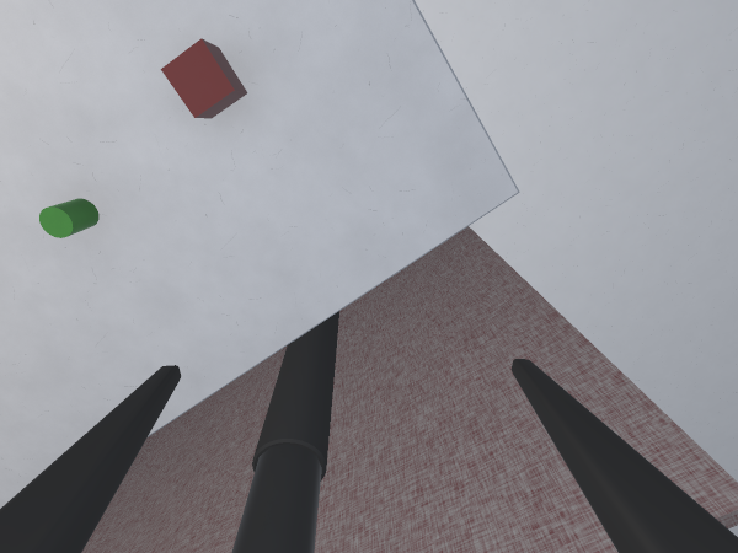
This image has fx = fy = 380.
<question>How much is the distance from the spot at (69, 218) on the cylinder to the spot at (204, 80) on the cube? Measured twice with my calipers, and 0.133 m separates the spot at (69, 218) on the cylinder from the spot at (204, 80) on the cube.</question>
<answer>0.133 m</answer>
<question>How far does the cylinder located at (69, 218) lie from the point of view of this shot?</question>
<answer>0.254 m</answer>
